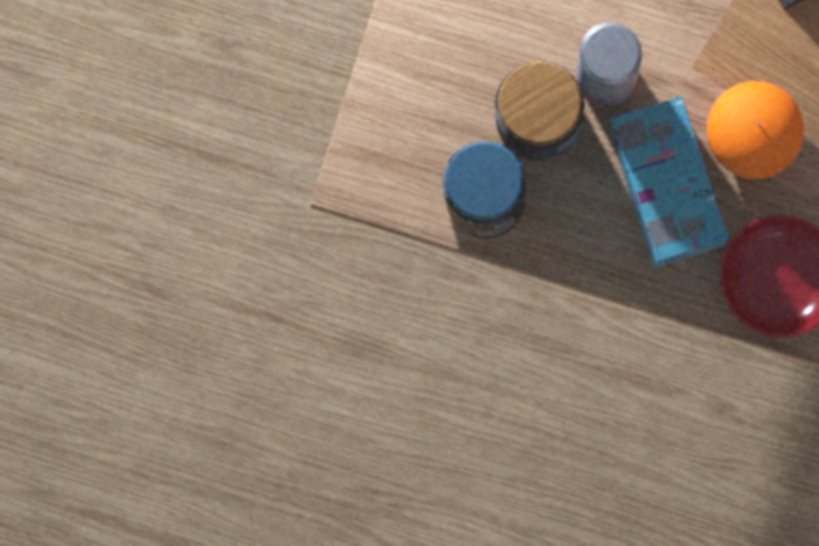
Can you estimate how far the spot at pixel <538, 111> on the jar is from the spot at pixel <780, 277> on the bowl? 0.27m
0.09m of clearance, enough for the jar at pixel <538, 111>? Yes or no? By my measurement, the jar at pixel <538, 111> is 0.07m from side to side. Yes
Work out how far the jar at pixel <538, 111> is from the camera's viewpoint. 2.43m
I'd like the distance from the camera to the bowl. 2.51m
